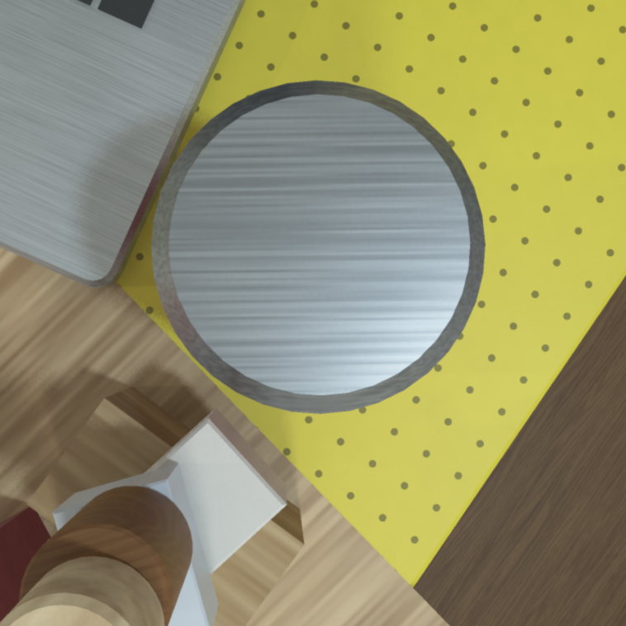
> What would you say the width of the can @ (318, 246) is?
Around 65 mm across.
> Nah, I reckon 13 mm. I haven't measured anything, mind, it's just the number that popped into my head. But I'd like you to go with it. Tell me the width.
65 mm or so.
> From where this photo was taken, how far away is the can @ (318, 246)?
Depth: 148 mm.
